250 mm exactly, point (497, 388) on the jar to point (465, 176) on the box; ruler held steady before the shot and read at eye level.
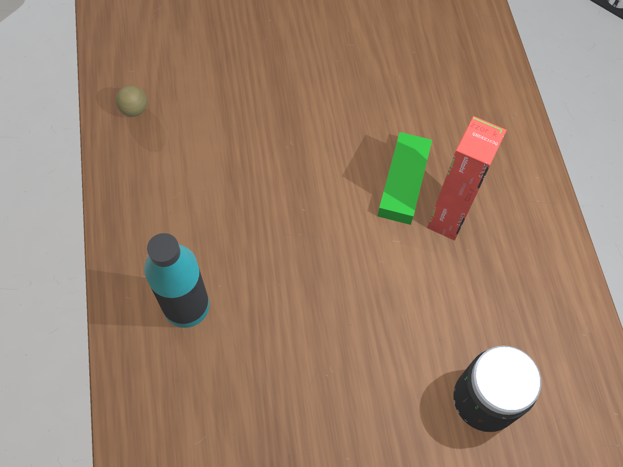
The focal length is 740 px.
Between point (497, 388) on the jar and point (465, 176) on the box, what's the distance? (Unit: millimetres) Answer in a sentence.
I'll go with the given 250 mm.
